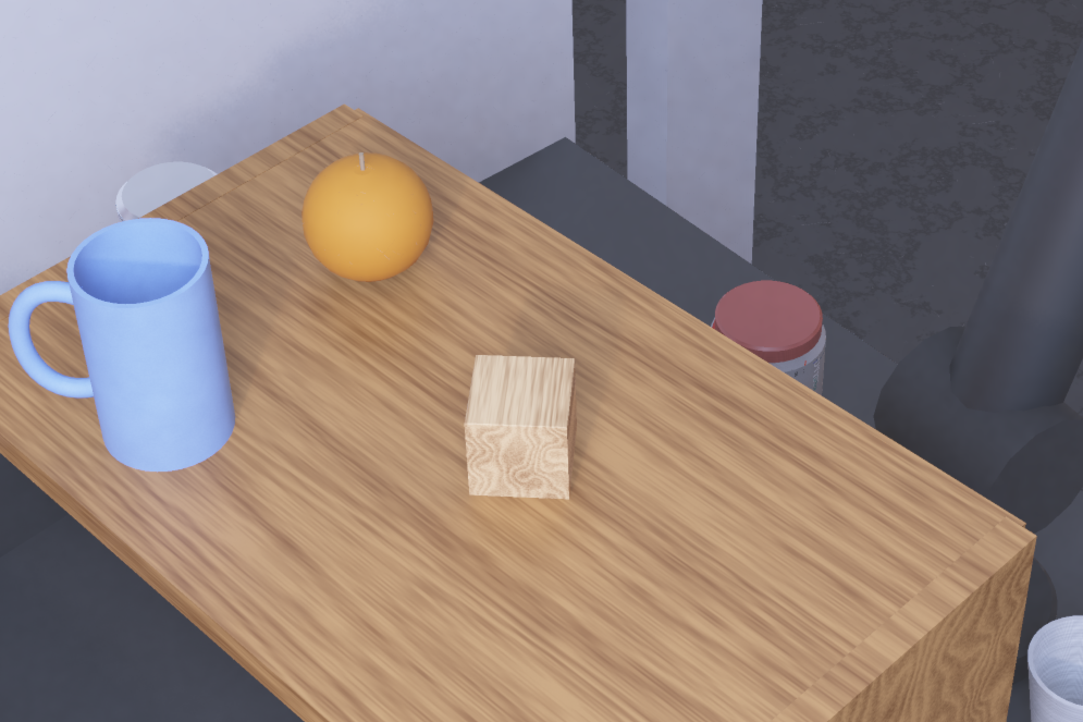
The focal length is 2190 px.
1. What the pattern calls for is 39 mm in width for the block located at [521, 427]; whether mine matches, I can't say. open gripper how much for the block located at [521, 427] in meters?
0.052 meters
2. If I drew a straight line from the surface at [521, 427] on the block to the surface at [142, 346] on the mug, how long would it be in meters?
0.181 meters
